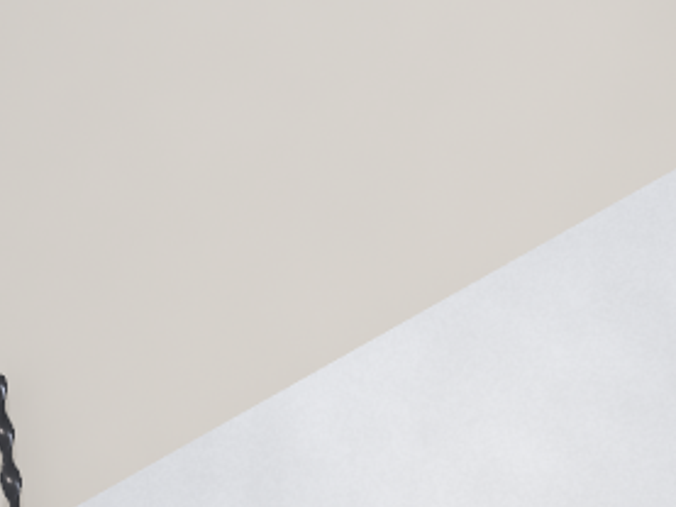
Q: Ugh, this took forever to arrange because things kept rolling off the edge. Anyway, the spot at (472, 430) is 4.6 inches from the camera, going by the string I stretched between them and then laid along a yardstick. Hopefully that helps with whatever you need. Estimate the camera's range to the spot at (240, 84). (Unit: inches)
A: Around 5.5 inches
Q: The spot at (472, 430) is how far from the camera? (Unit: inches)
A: 4.6 inches
